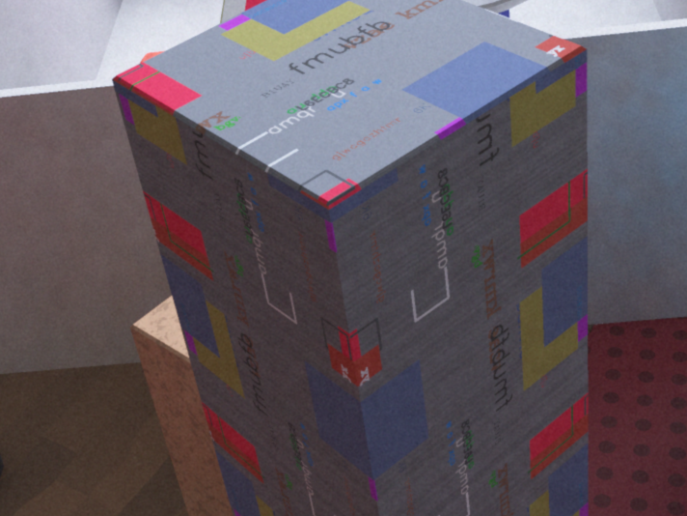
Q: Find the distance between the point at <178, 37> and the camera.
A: 65.2 centimeters
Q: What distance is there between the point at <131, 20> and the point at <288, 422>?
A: 46.4 centimeters
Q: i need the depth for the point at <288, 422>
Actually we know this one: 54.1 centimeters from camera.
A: 54.1 centimeters
